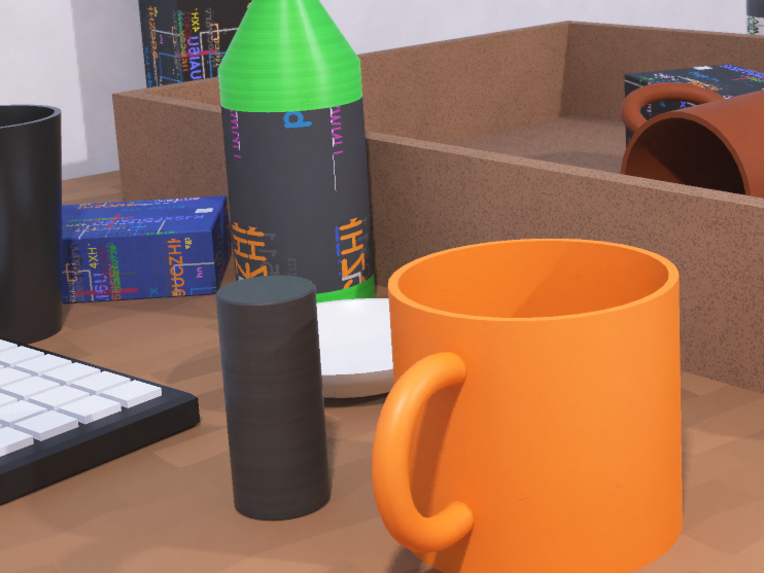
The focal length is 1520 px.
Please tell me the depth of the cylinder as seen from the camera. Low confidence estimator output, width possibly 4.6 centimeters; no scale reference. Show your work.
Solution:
Physical span ≈ 3.2 cm
Edge pixels: (224, 401), (323, 394)
Apparent span = √((323 - 224)² + (401 - 394)²) = 99 px
Depth = focal length · physical span / apparent span = 1520 · 3.2 / 99 = 49.1 cm
